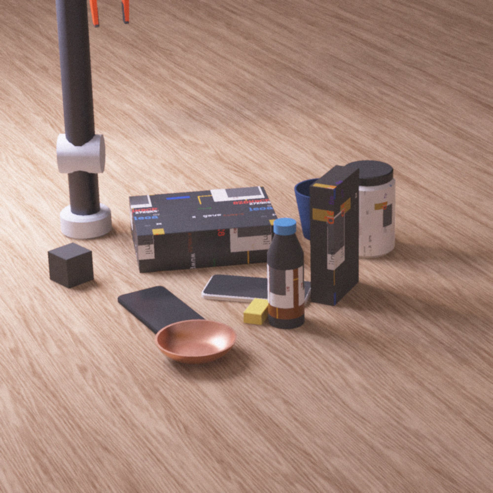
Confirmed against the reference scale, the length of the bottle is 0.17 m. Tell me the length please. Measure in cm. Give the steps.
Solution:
True span ~ 17.0 cm, as given
Answer: 17.0 cm
